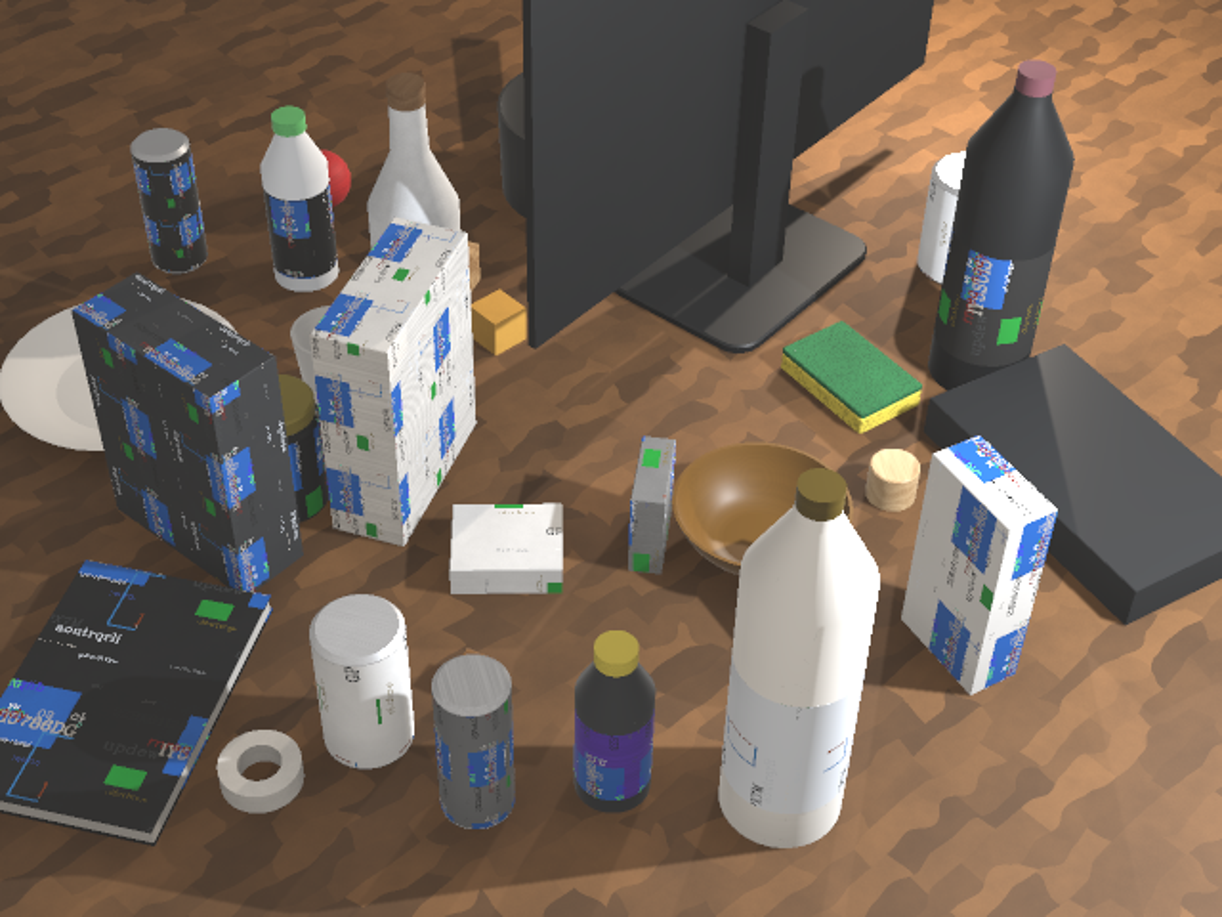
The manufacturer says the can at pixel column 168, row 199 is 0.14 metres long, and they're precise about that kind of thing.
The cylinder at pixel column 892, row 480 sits 1.52 metres from the camera.
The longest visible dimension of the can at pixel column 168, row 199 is 0.14 metres.
